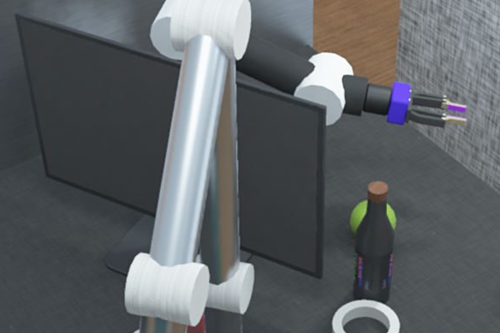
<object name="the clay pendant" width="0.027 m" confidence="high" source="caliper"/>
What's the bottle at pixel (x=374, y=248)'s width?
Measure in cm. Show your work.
Distance ≈ 183.0 cm
Endpoints: (356, 241), (393, 243)
Size in the image = √((393 − 356)² + (243 − 241)²) = 37 px
Focal length ≈ 1180 px
Real size = distance × size in the image ÷ focal length = 183.0 × 37 ÷ 1180 = 5.7 cm
